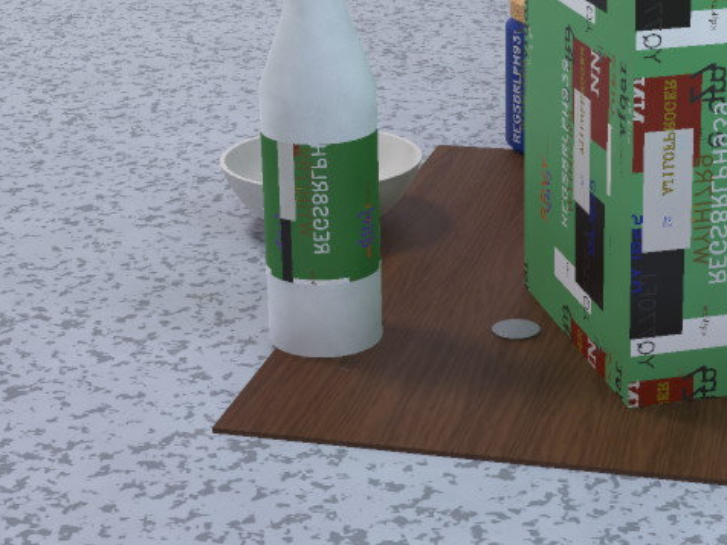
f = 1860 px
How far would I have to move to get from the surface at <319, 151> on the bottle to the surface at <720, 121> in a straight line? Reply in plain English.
Somewhere around 199 millimetres.
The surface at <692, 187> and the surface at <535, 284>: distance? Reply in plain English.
Around 180 millimetres.
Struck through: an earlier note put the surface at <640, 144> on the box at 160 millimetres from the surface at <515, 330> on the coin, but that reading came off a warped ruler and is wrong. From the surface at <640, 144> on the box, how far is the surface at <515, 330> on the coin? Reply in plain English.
About 169 millimetres, straight-line.
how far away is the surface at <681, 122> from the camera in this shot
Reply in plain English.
The depth is 853 millimetres.
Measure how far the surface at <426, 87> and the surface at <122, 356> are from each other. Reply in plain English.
Close to 544 millimetres.
